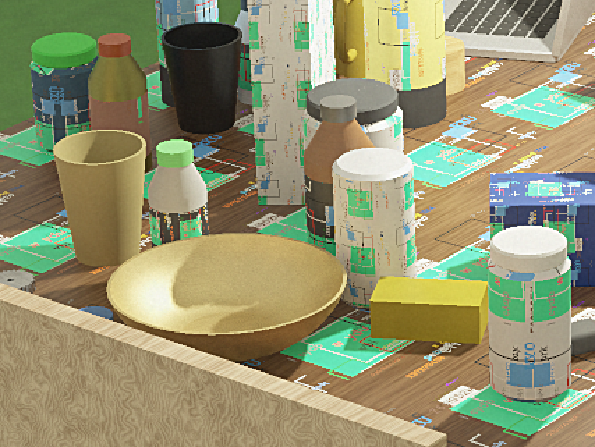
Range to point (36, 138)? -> about 2.83 meters
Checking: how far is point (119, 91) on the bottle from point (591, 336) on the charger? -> about 0.57 meters
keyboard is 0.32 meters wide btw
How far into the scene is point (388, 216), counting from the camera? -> about 2.43 meters
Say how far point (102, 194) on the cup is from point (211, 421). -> about 0.54 meters
